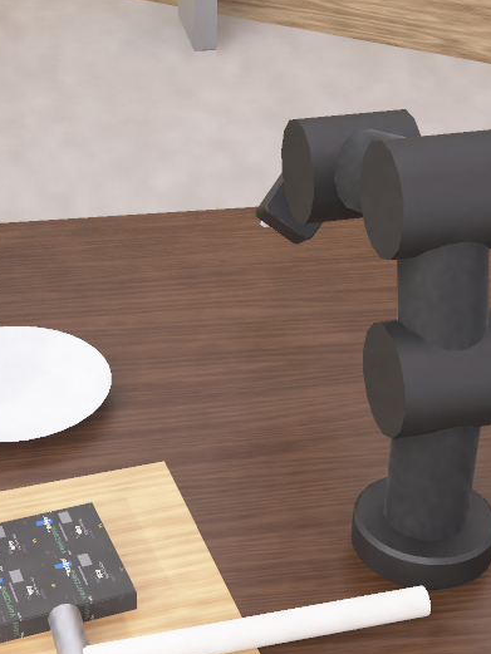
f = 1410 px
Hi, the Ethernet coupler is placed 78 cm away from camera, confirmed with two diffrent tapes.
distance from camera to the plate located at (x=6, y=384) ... 145 cm
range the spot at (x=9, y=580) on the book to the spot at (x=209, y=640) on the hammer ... 18 cm
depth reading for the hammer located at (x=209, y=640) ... 112 cm
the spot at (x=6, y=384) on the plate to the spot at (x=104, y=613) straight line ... 36 cm
